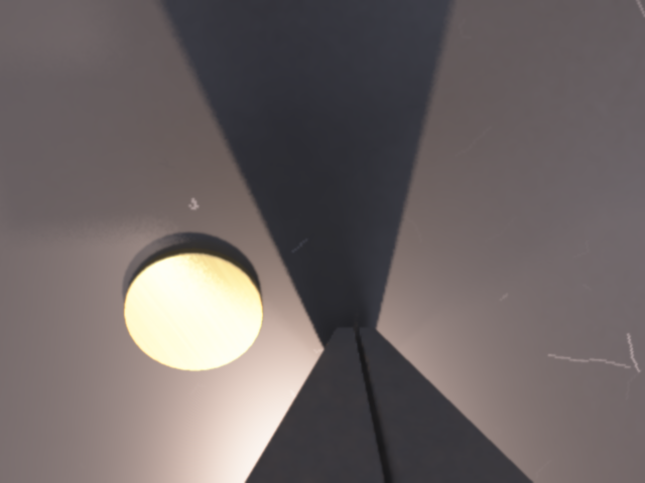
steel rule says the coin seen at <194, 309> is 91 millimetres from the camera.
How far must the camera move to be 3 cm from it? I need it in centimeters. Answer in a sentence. That comes to 6.1 cm.
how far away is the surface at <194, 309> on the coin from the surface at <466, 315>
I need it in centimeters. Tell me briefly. Straight line: 4.2 cm.
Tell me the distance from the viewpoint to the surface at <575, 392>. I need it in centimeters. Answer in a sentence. That's 10.9 cm.
